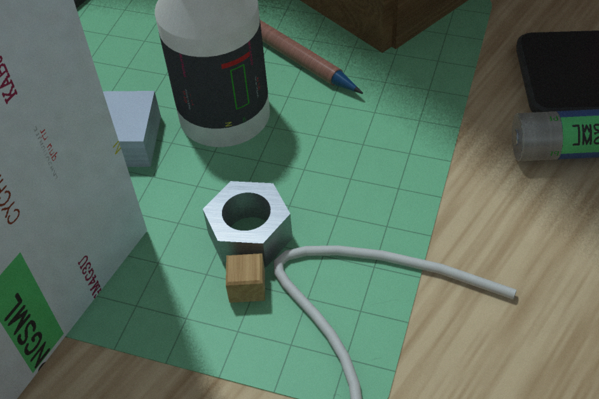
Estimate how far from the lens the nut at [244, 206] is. approx. 42.8 cm
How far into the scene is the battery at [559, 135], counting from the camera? approx. 43.2 cm
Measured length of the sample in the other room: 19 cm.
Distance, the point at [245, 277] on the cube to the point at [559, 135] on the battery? approx. 18.2 cm
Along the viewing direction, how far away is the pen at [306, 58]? approx. 49.9 cm
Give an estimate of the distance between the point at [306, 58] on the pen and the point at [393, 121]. approx. 6.9 cm
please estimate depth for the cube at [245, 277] approx. 39 cm
